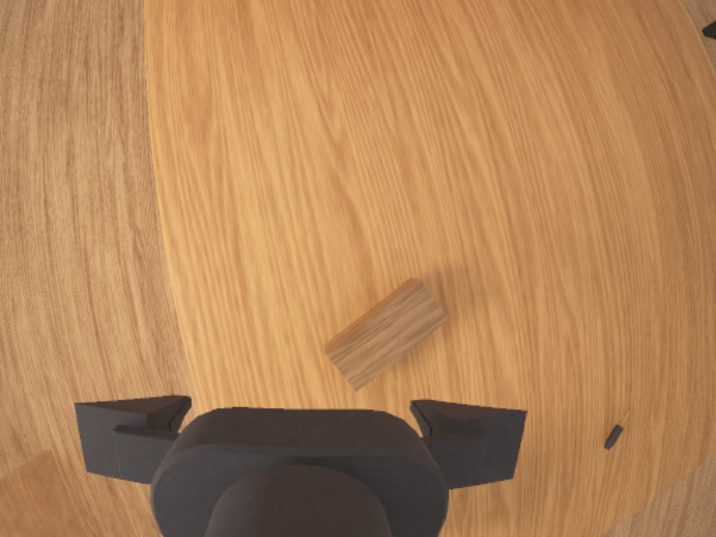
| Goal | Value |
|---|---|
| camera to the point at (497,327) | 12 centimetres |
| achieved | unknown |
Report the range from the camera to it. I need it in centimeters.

30.2 cm.

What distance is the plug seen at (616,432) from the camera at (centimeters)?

31.1 cm.

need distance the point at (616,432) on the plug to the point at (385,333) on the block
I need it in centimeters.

27.7 cm.

